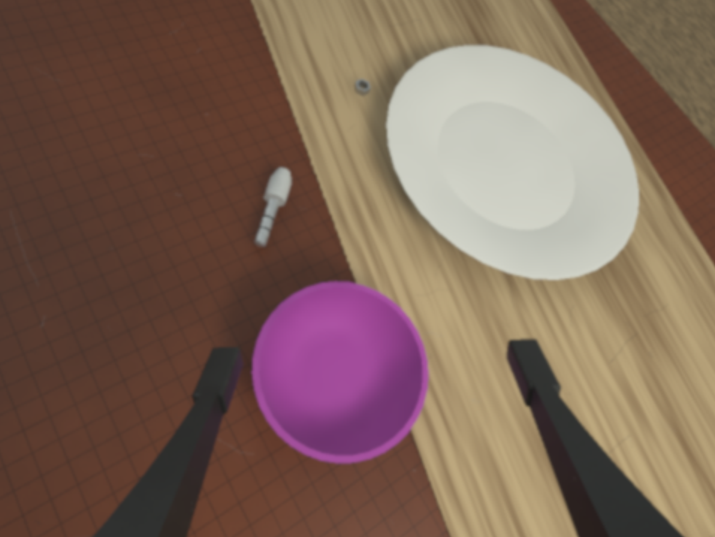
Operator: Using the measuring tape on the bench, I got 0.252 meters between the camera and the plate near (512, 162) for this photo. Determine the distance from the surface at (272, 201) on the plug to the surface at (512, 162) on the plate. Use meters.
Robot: Approx. 0.131 meters.
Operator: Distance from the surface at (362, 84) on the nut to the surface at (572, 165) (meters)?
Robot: Approx. 0.124 meters.
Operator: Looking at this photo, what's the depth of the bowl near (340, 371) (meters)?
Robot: Approx. 0.189 meters.
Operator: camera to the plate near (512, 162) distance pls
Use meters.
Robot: 0.252 meters.
